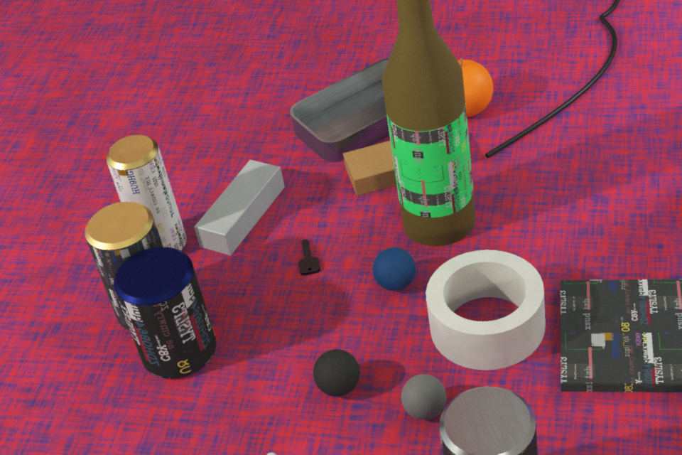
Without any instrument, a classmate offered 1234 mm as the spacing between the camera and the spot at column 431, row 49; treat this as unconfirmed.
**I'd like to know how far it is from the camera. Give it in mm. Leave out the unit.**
1106

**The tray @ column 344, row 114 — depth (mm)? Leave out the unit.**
1422

